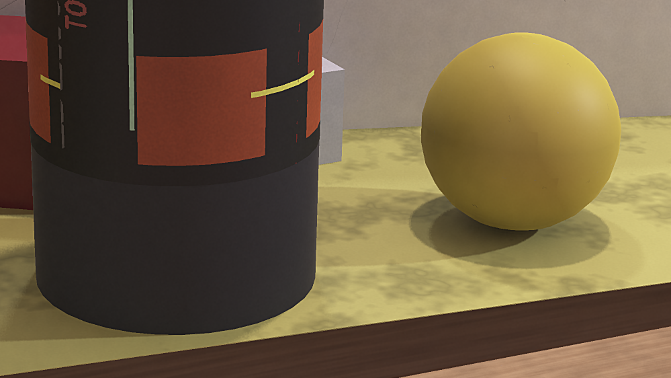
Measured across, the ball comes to 5.5 cm.
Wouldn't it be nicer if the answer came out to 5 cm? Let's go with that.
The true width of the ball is 5.5 cm.
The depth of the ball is 42.9 cm.
